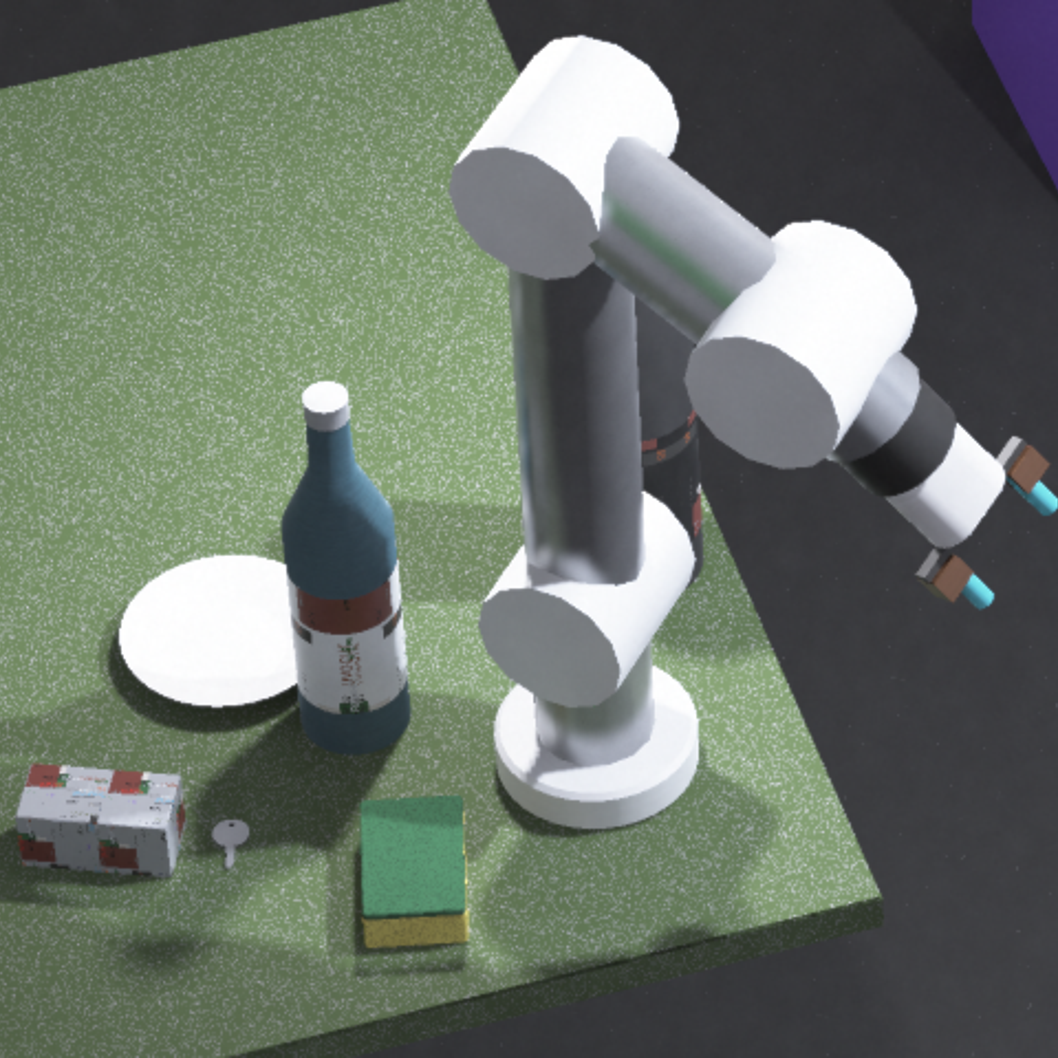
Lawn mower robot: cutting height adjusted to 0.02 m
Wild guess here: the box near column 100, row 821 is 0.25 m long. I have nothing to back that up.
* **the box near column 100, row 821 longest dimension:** 0.11 m.
